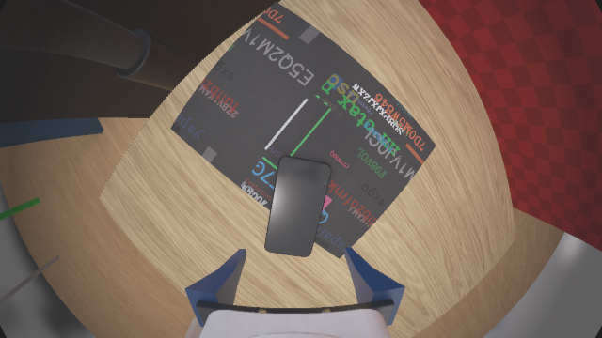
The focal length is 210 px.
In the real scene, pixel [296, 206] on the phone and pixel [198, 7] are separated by 54.5cm, point to point.
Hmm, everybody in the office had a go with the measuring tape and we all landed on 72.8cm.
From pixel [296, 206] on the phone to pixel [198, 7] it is 72.8cm.
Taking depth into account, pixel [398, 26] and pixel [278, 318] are 52cm apart.
